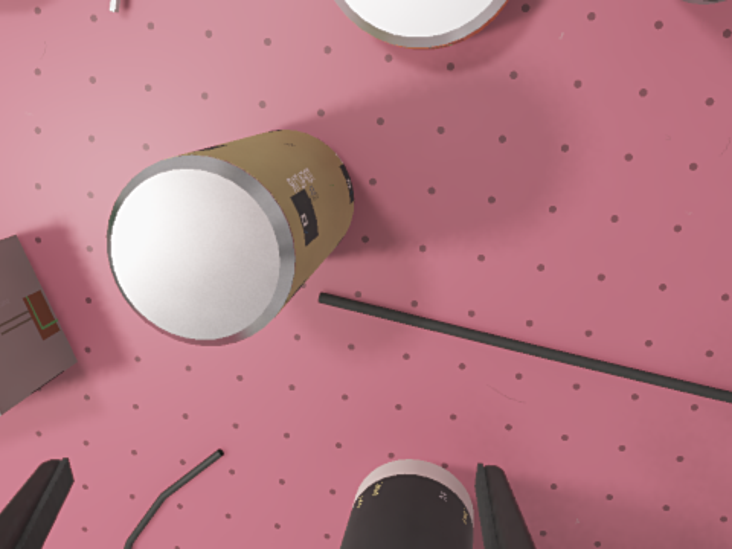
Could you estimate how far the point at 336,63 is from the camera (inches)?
Around 13.2 inches.
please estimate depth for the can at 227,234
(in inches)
Around 9.3 inches.
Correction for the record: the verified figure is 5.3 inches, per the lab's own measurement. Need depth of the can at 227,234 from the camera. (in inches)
5.3 inches.
